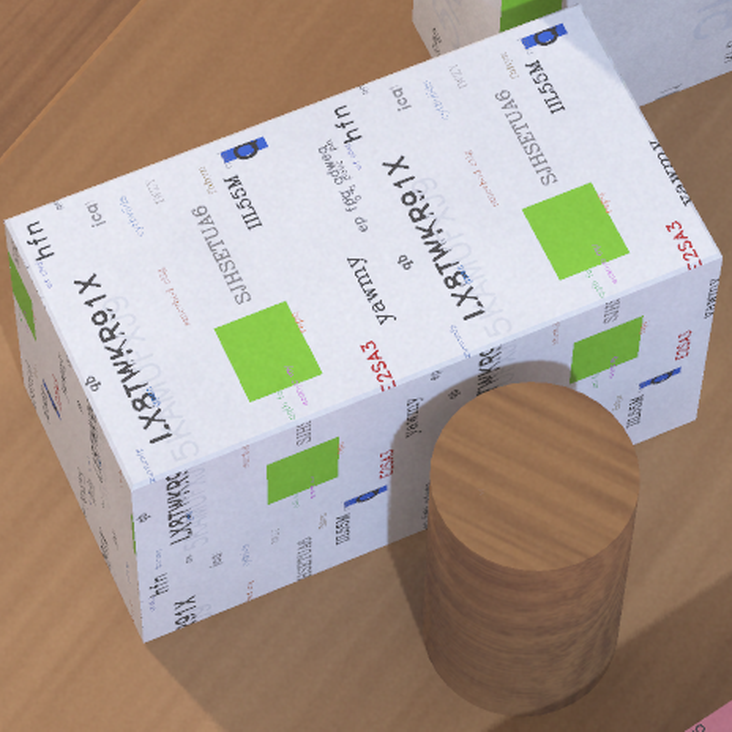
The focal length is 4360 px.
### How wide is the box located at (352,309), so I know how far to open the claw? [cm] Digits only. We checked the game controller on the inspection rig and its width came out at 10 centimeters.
7.5

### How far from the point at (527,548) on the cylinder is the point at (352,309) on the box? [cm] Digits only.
6

